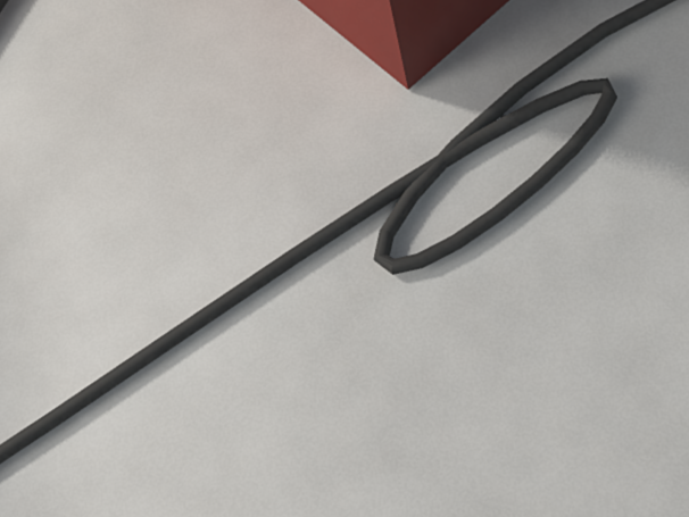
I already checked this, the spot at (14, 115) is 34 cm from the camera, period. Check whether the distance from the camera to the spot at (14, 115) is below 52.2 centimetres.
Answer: Yes.
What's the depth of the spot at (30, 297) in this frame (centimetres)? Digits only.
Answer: 30.9
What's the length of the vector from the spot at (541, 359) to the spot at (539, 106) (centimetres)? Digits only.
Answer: 8
